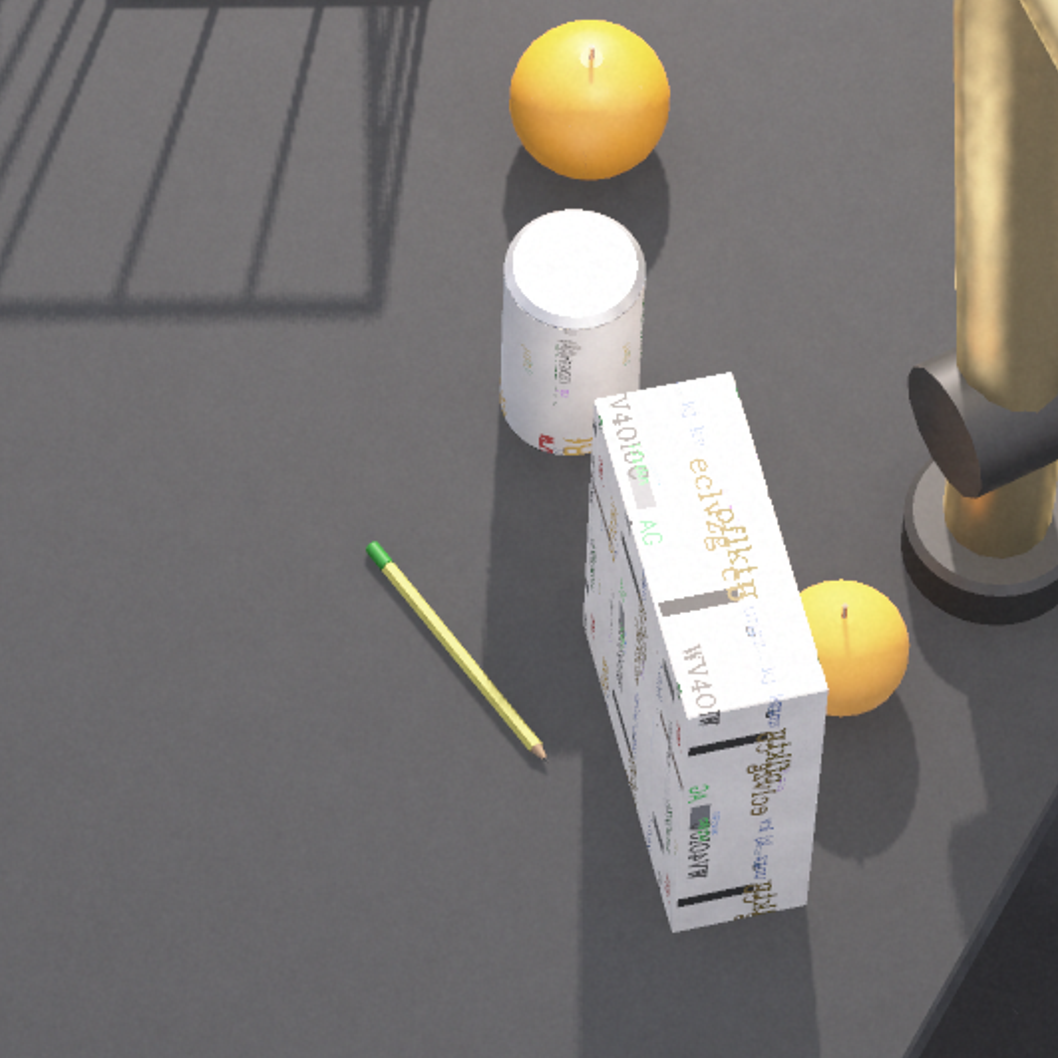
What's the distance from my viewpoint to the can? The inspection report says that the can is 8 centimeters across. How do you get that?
Physical size ≈ 8.0 cm (from the question)
Endpoints: (502, 330), (641, 335)
Size in the image = √((641 - 502)² + (335 - 330)²) = 139 px
Focal length ≈ 8220 px
Depth = focal length · physical size / size in the image = 8220 · 8.0 / 139 = 473.1 cm
